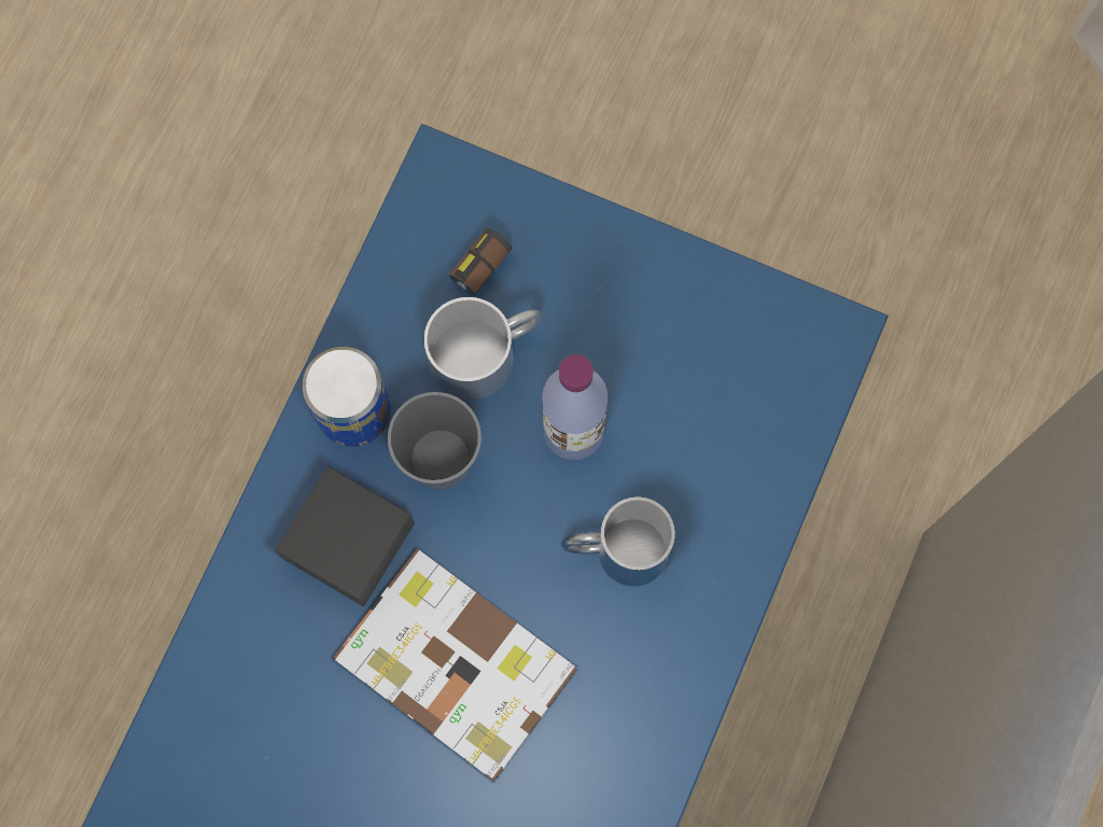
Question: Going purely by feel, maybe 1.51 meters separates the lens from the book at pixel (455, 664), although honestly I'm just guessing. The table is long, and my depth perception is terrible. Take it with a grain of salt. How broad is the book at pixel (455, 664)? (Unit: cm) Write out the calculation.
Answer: Distance ≈ 181.1 cm
Endpoints: (414, 718), (496, 608)
Apparent size = √((496 - 414)² + (718 - 608)²) = 137 px
Focal length ≈ 1910 px
Actual size = distance · apparent size / focal length = 181.1 · 137 / 1910 = 13.0 cm
